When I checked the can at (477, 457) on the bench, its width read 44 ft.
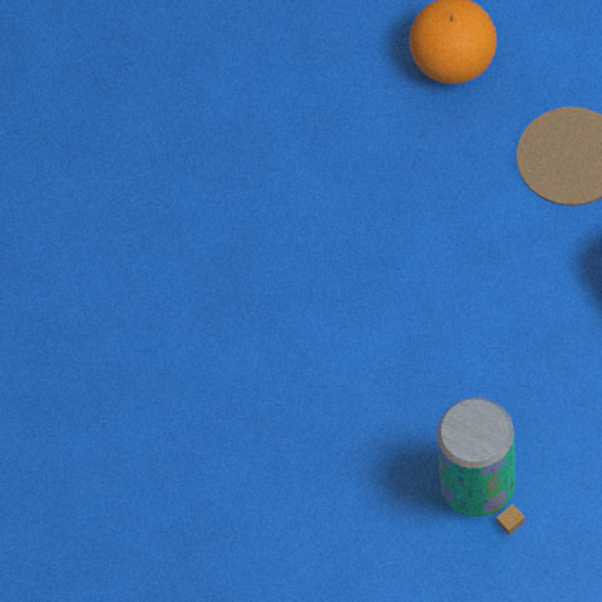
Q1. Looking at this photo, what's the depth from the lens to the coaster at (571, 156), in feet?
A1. ~10.2 ft

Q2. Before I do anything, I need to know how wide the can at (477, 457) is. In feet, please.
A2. Roughly 0.2 ft. The 44 ft figure must have the wrong number or unit.

